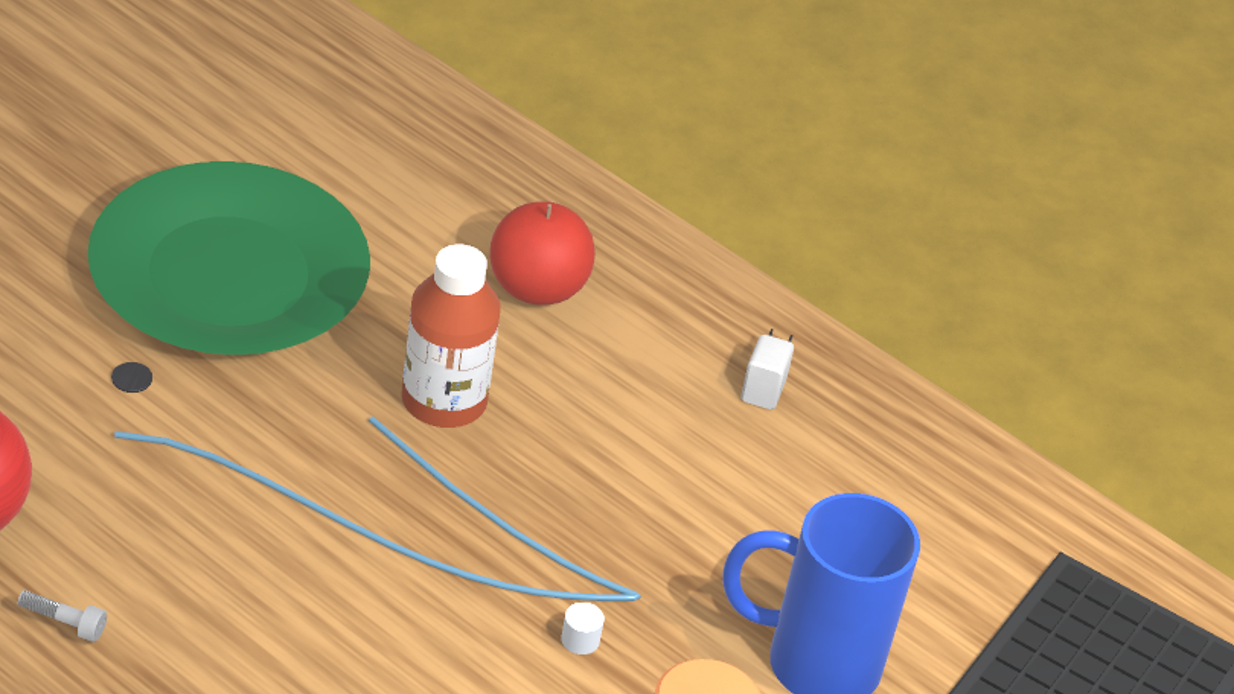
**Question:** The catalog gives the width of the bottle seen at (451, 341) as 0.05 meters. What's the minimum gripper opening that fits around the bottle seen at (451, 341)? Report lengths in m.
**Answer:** 0.05

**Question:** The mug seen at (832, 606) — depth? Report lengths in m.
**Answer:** 1.64

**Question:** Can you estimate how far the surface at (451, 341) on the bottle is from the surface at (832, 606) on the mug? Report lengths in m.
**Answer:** 0.28

